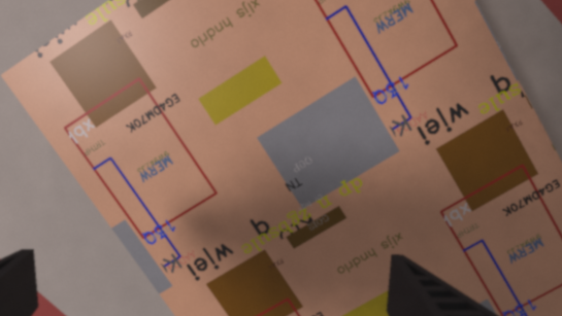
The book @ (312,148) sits 20.1 centimetres from the camera.
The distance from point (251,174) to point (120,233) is 6 centimetres.
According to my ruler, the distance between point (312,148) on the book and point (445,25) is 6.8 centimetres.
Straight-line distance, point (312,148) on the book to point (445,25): 6.8 centimetres.
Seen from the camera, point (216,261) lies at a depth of 21.1 centimetres.
